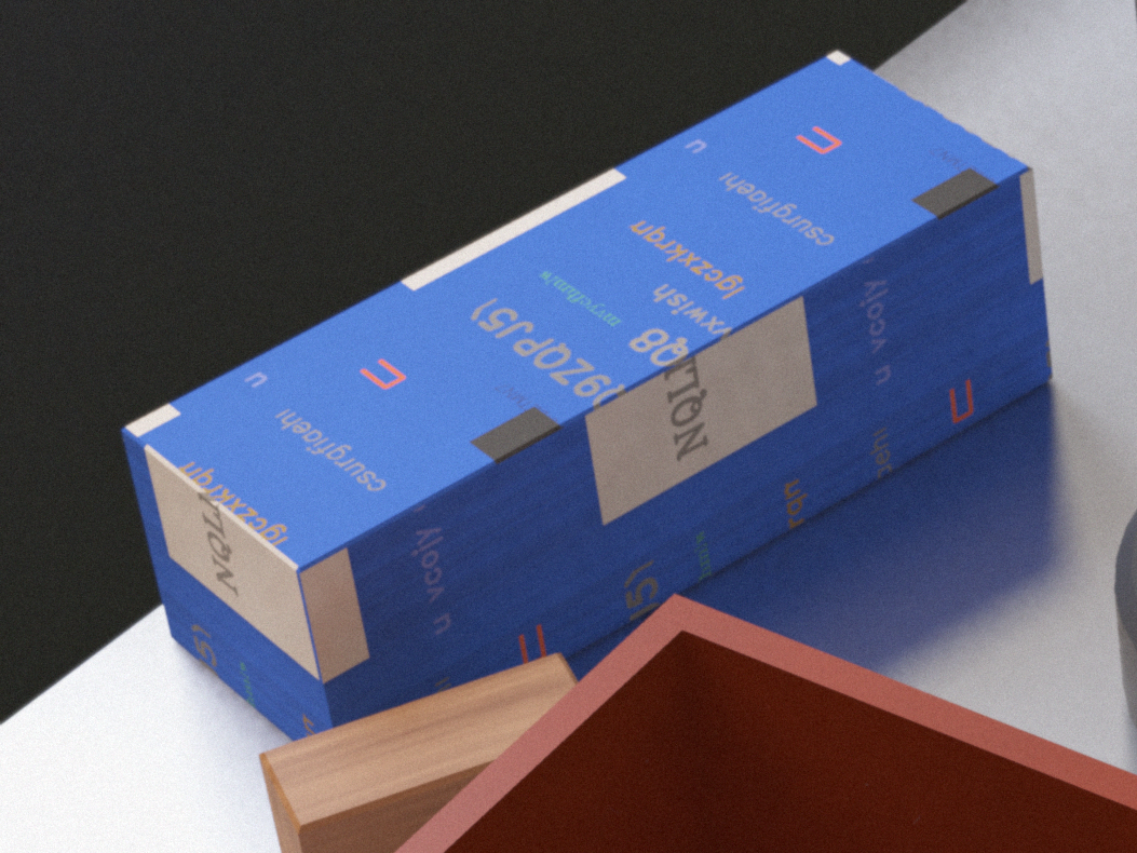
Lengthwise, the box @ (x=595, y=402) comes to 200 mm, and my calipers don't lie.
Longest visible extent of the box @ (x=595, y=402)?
200 mm end to end.

